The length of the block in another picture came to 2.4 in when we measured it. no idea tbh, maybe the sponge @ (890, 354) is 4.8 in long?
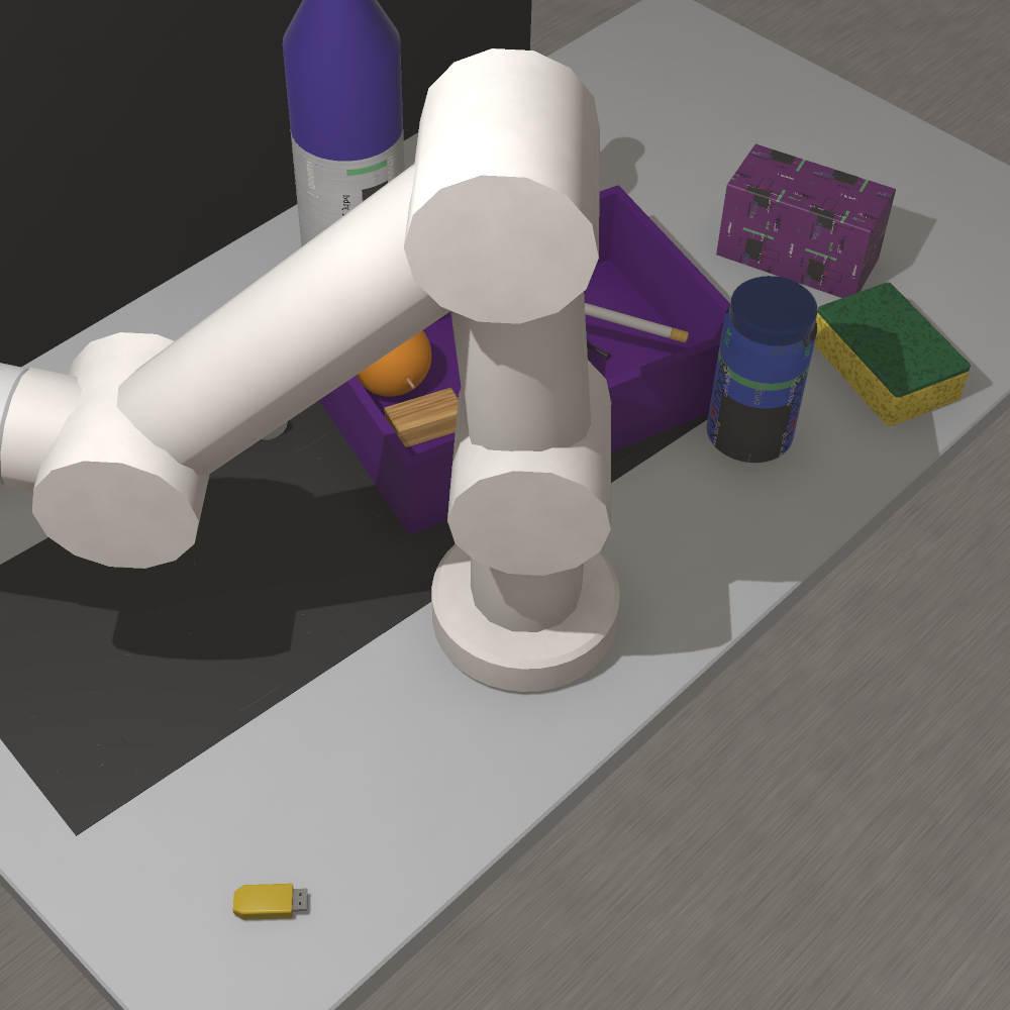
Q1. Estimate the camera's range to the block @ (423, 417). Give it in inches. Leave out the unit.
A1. 49.9

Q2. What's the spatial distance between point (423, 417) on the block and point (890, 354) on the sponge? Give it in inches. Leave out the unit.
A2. 14.7

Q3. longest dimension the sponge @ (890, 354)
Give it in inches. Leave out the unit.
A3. 4.7

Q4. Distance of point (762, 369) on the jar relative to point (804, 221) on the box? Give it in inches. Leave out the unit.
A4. 9

